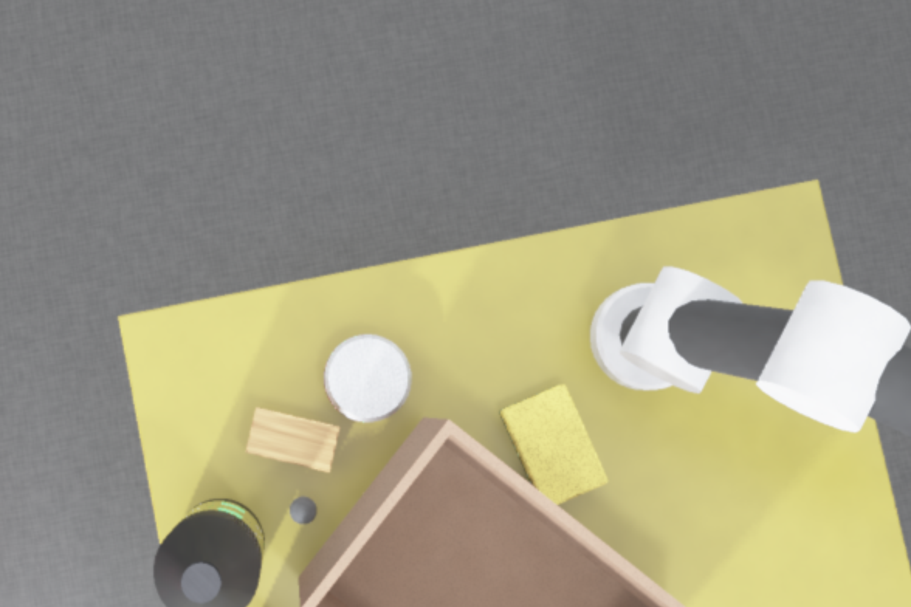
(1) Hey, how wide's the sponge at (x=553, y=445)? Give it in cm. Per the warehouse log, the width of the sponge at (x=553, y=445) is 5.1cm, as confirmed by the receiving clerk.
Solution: 5.1cm
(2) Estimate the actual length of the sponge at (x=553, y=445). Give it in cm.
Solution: 7.9cm
